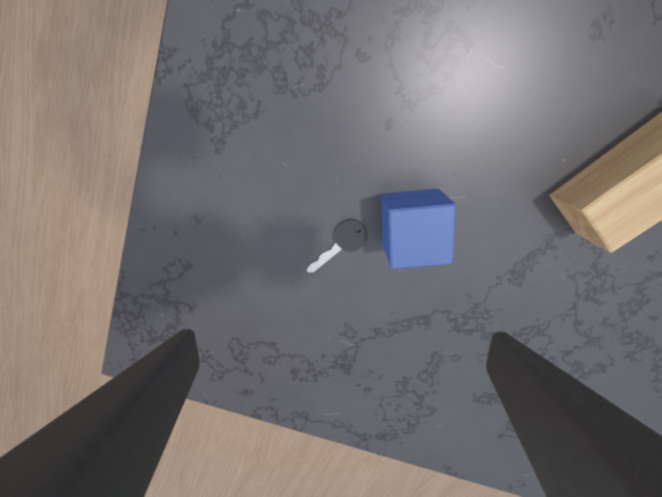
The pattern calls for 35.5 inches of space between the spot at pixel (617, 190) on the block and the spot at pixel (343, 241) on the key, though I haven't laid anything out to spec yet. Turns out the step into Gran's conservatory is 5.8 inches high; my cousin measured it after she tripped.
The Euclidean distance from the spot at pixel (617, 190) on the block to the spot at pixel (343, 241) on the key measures 6.8 inches.
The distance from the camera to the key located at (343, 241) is 10.2 inches.
